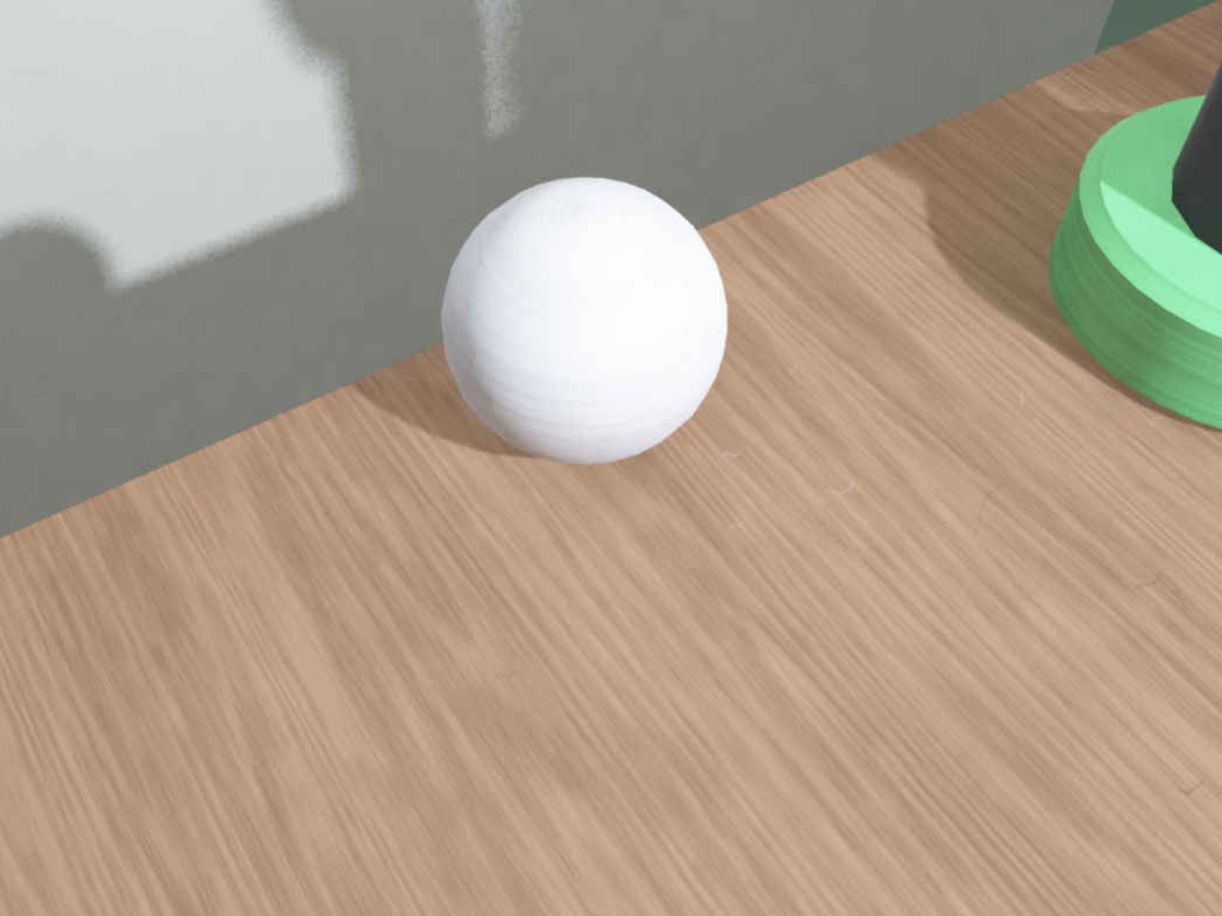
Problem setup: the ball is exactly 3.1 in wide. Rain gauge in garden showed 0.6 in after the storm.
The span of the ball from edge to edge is 3.1 in.
